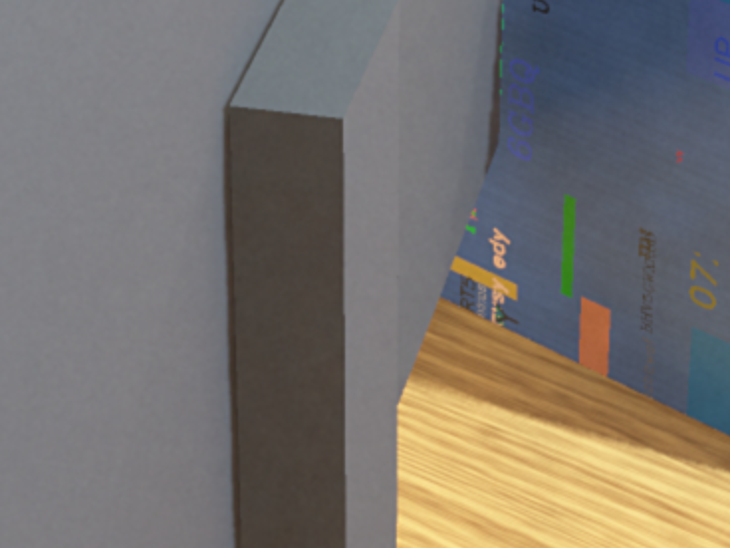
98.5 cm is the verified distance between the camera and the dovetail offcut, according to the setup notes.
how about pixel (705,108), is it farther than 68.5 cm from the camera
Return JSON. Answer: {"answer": true}
